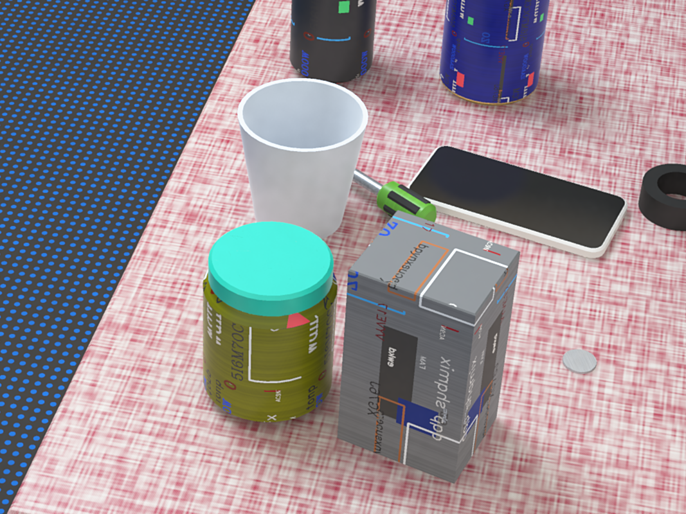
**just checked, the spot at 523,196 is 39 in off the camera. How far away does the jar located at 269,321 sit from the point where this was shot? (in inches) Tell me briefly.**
31.6 in from the camera.

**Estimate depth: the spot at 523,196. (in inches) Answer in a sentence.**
It's 39 in away.

